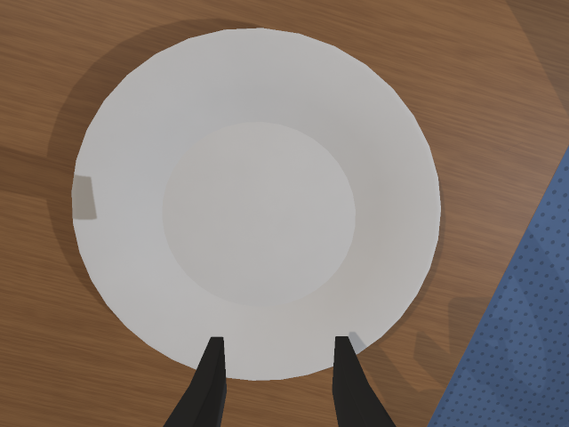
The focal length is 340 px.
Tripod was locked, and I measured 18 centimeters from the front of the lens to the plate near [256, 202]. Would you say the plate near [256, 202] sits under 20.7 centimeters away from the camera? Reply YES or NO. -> YES.
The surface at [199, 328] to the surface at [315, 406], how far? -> Straight line: 9.5 centimeters.
